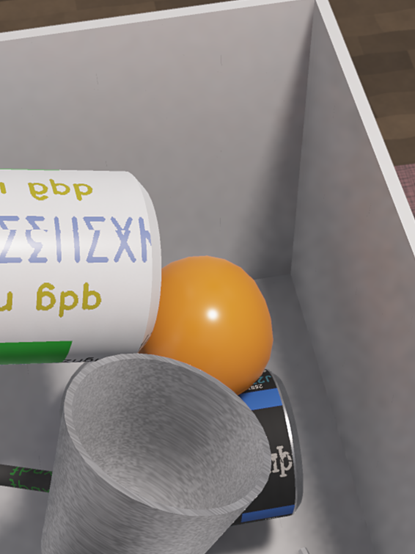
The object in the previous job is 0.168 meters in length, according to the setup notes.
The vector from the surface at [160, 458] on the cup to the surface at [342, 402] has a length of 0.166 meters.
